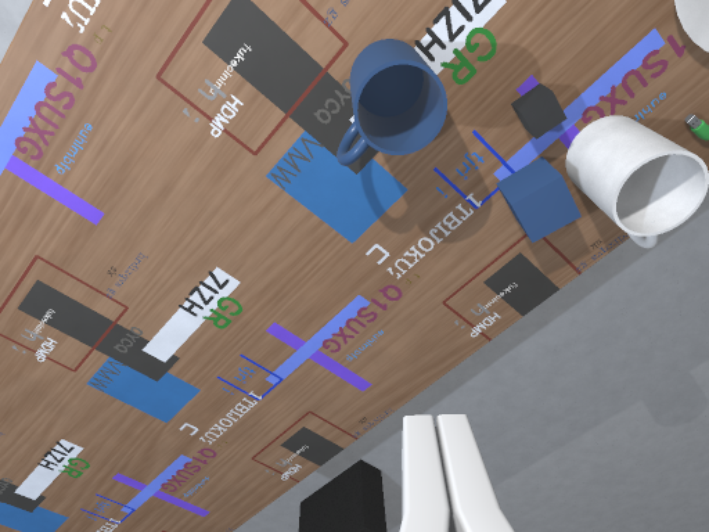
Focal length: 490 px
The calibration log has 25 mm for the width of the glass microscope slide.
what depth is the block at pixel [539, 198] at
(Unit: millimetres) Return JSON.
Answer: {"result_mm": 454}
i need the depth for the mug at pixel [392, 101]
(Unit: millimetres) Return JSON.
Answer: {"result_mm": 447}
